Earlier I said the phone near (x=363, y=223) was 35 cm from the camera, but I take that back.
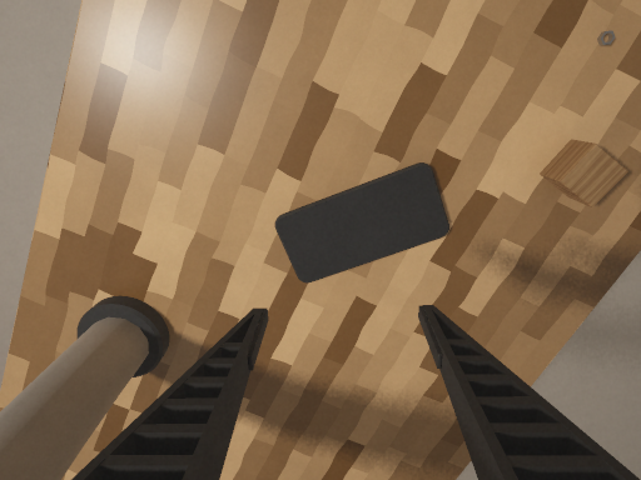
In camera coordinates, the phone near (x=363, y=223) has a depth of 36.4 cm.
